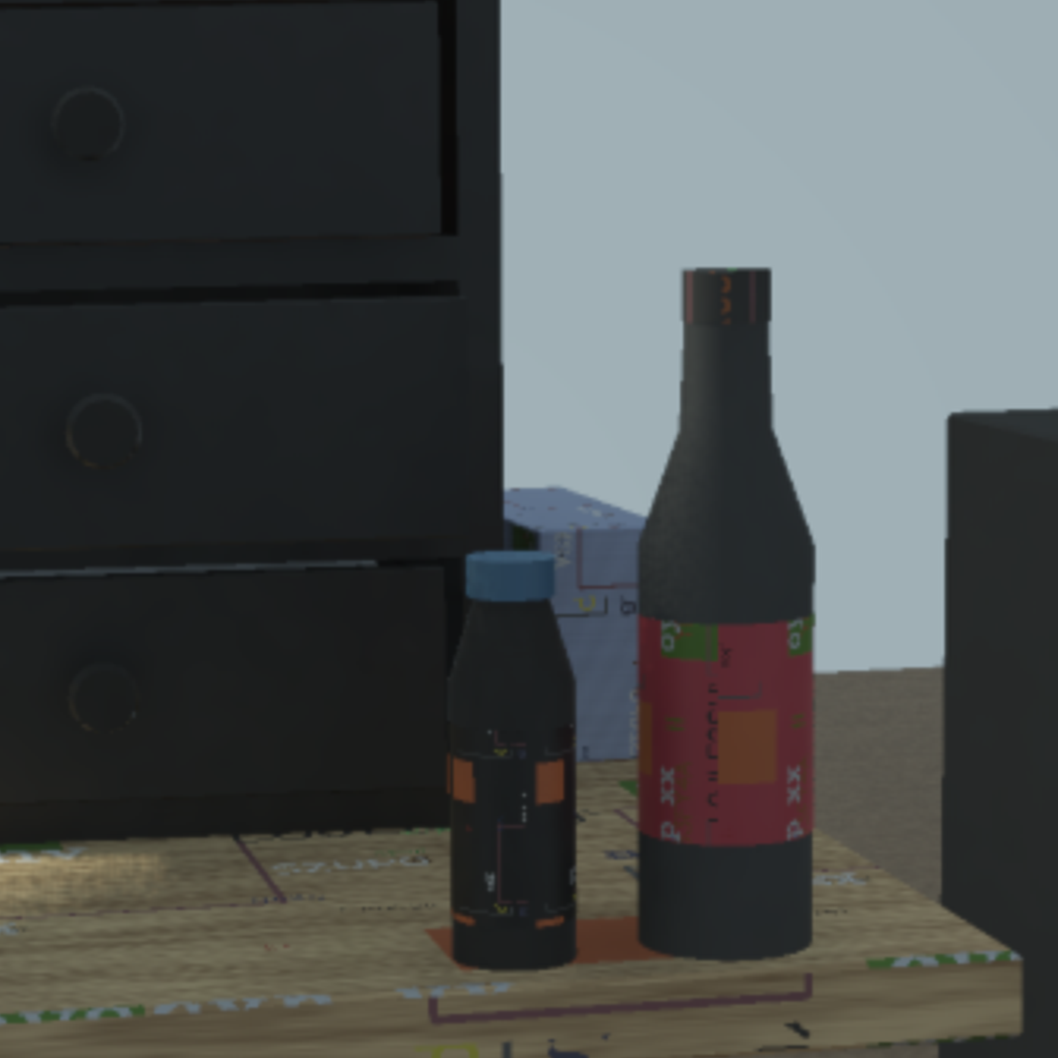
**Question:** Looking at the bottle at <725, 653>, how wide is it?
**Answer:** 0.059 meters

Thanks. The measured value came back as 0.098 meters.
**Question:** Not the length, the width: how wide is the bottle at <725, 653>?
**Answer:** 0.098 meters

